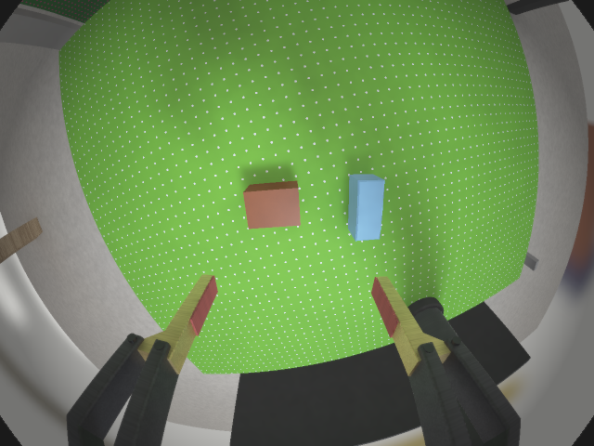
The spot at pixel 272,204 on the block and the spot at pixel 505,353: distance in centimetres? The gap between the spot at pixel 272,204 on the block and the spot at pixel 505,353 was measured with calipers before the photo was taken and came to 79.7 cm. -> I'll go with the given 79.7 cm.
